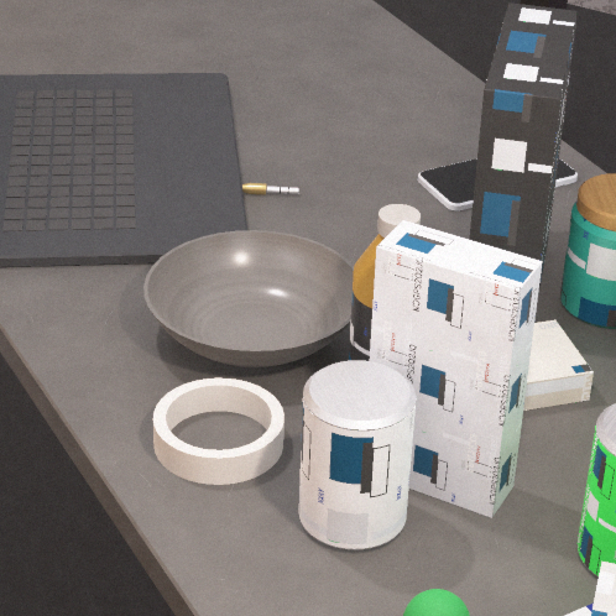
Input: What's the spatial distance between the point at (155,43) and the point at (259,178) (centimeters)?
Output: 31 centimetres
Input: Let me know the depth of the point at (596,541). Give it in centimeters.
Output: 109 centimetres
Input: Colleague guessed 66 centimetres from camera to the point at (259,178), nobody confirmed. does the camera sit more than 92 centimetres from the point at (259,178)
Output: Yes
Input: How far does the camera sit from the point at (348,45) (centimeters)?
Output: 178 centimetres
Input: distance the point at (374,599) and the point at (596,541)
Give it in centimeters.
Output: 15 centimetres
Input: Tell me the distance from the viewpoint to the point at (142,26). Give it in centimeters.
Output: 180 centimetres
